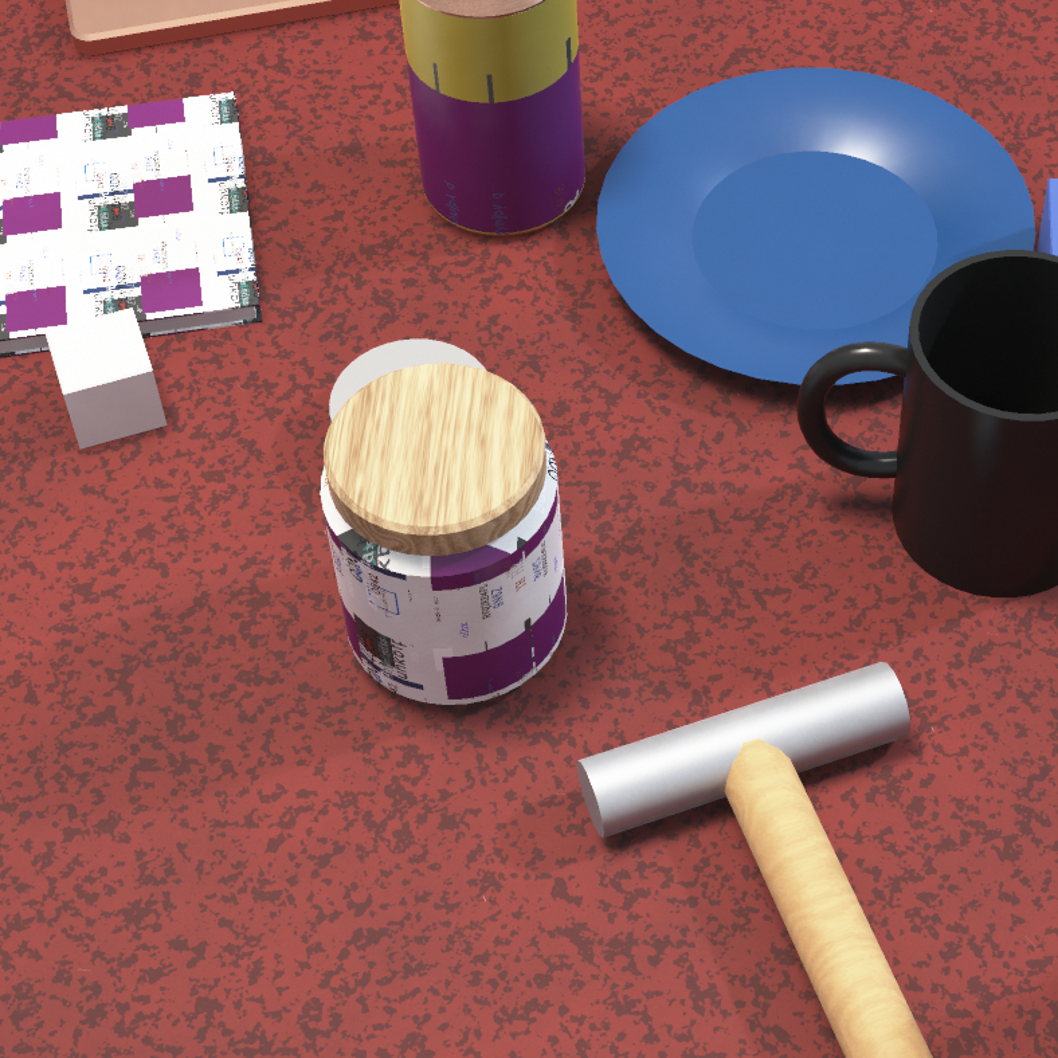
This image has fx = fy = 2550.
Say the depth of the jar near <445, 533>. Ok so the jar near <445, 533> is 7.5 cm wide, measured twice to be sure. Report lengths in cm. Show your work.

Actual size ≈ 7.5 cm (from the question)
Opposite edges: (331, 555), (558, 512)
Size in the image = √((558 - 331)² + (555 - 512)²) = 231 px
Depth = focal length × actual size / size in the image = 2550 × 7.5 / 231 = 82.8 cm
